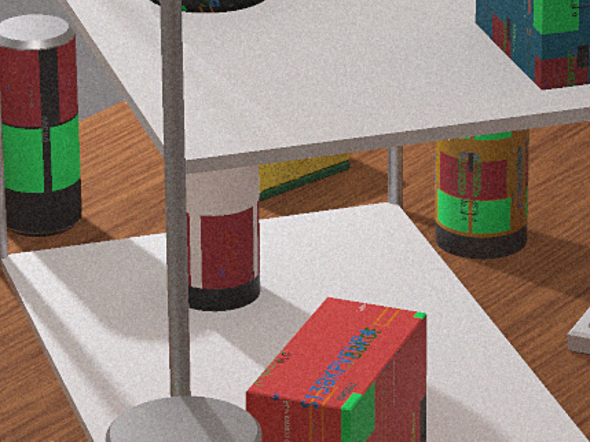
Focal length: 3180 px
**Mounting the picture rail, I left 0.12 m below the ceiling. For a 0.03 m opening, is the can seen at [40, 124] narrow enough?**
no

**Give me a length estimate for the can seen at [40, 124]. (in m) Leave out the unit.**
0.14

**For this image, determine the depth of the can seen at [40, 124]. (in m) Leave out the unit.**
1.99

